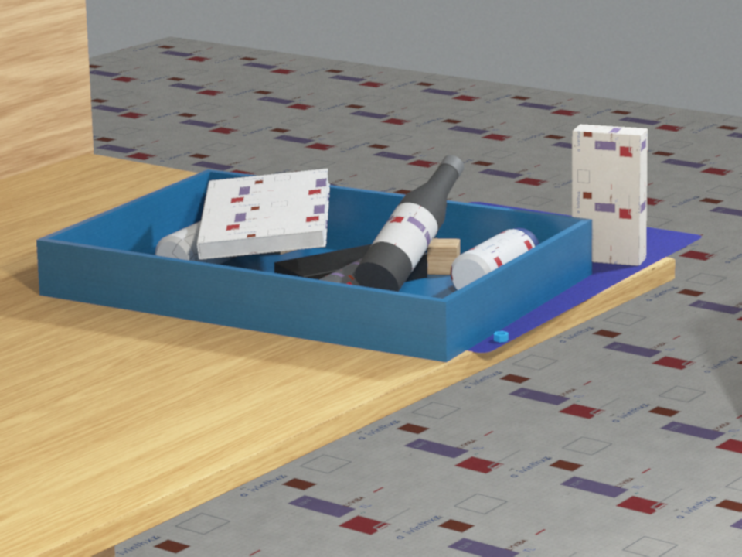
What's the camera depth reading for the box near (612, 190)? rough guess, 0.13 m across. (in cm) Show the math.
True size: about 9.7 cm
Edges: (573, 194), (646, 195)
Size in pixels = sqrt((646 - 573)^2 + (195 - 194)^2) = 73 px
Focal length: about 2560 px
Depth = focal length * true size / size in pixels = 2560 * 9.7 / 73 = 340.2 cm
